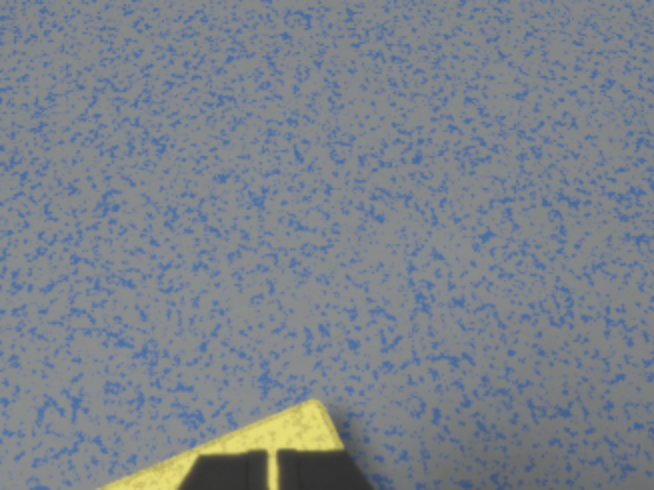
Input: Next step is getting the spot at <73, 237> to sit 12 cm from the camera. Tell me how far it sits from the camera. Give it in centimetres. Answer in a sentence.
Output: I'd estimate 27.8 cm.
